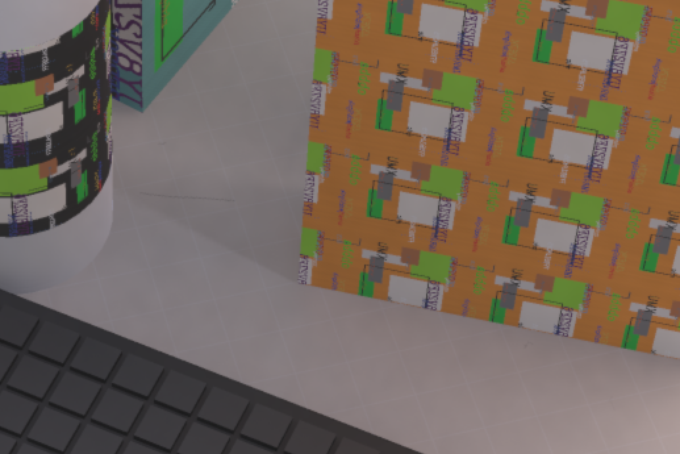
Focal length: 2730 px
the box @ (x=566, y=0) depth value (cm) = 99
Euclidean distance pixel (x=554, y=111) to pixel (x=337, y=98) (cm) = 8
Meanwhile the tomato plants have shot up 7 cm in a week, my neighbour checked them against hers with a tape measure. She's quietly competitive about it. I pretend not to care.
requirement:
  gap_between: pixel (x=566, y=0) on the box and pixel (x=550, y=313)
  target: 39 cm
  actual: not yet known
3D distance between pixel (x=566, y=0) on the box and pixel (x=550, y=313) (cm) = 19
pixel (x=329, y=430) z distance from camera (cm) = 110
